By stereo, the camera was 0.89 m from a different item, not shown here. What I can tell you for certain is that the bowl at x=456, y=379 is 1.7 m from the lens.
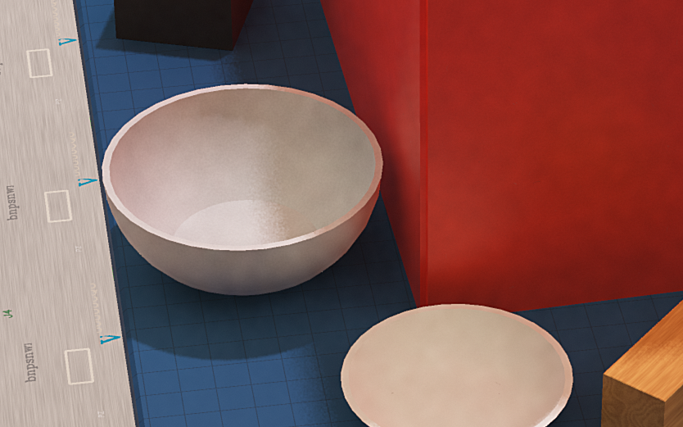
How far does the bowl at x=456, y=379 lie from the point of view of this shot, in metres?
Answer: The depth is 1.7 m.
